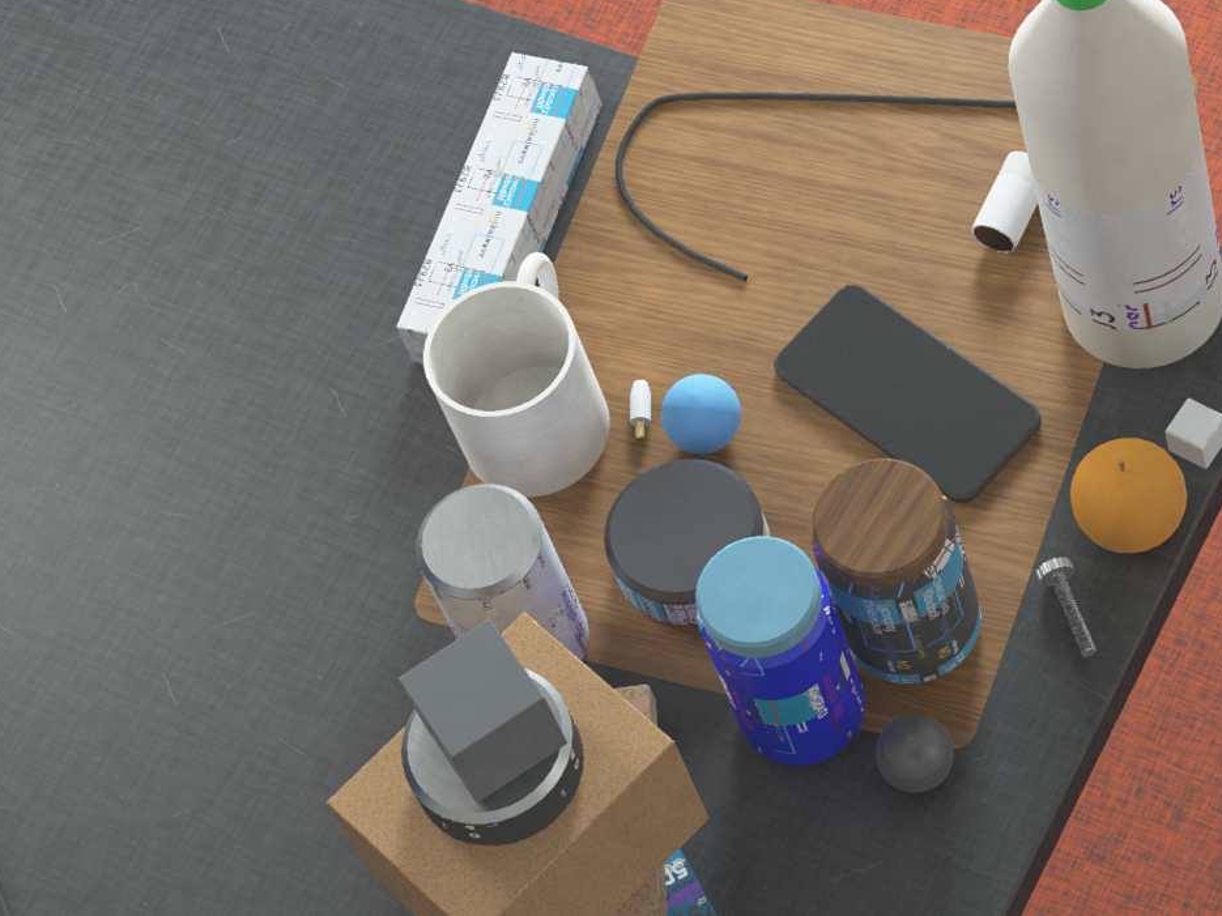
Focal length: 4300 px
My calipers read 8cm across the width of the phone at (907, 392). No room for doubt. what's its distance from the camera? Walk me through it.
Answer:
True size ≈ 8.0 cm (from the question)
Endpoints: (872, 442), (943, 342)
Apparent size = √((943 - 872)² + (442 - 342)²) = 123 px
Distance from the camera = focal length × true size / apparent size = 4300 × 8.0 / 123 = 279.7 cm
